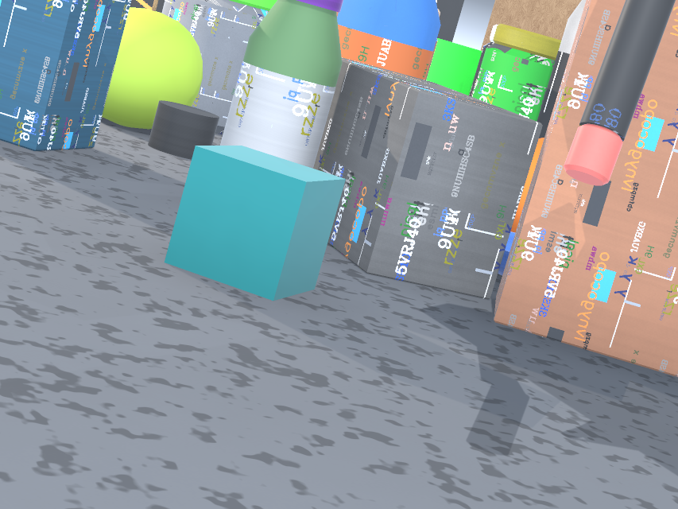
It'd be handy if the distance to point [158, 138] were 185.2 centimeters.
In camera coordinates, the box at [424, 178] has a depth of 63.2 centimeters.
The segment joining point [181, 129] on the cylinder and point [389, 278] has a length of 23.4 centimeters.
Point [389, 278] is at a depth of 63.9 centimeters.
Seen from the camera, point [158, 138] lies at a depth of 83.6 centimeters.
